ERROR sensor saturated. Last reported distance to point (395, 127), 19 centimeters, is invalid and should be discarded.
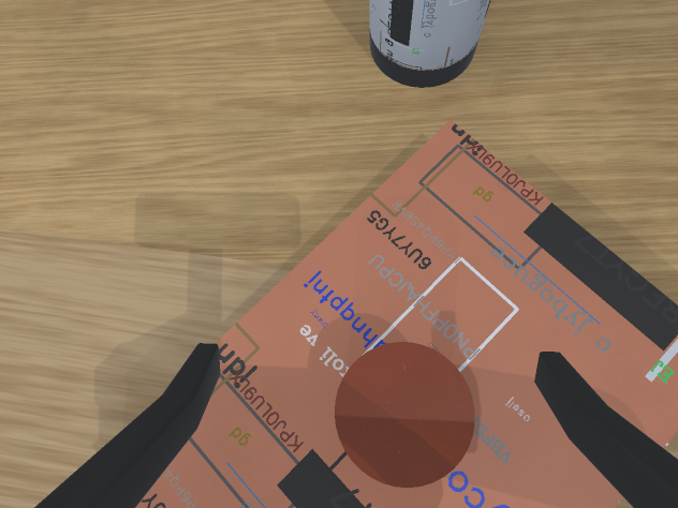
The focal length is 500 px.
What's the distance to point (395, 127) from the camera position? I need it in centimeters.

Somewhere near 26 centimeters.

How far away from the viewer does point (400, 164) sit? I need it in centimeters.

26 centimeters.

